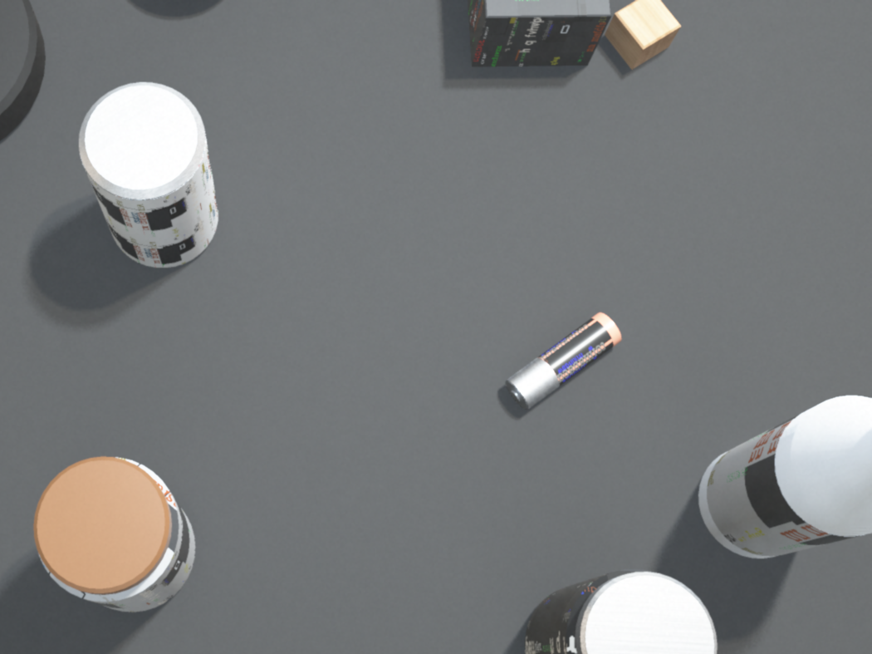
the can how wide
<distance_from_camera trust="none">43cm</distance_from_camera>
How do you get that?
Depth: about 65.6 cm
Edge pixels: (95, 194), (209, 156)
Span in the image = sqrt((209 - 95)^2 + (194 - 156)^2) = 120 px
Focal length: about 1260 px
Real span = depth * span in the image / focal length = 65.6 * 120 / 1260 = 6.2 cm
